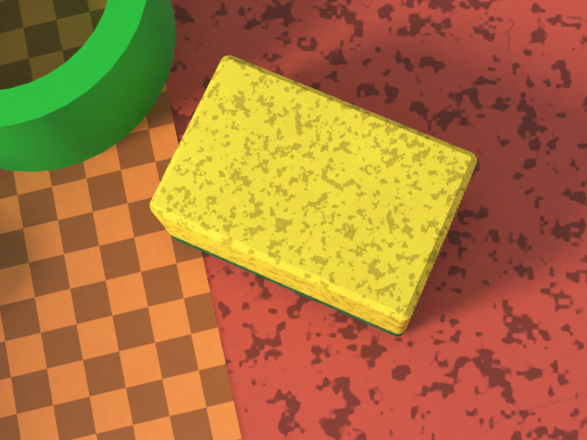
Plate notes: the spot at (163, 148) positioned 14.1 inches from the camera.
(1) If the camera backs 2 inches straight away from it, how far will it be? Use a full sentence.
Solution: That comes to 16.1 inches.
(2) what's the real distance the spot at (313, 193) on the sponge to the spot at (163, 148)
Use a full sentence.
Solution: From the spot at (313, 193) on the sponge to the spot at (163, 148) it is 2.9 inches.
